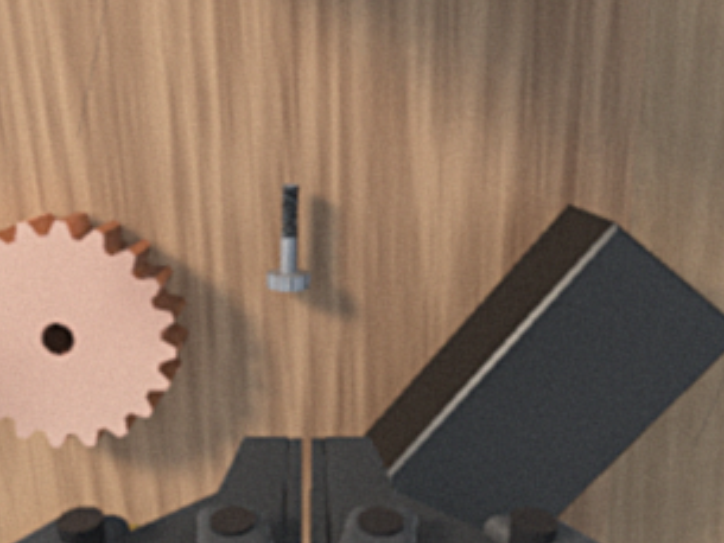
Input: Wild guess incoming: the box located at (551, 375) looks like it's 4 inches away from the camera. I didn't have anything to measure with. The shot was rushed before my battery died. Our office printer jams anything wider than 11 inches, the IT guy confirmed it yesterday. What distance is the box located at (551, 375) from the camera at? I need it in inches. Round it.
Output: 5 inches.
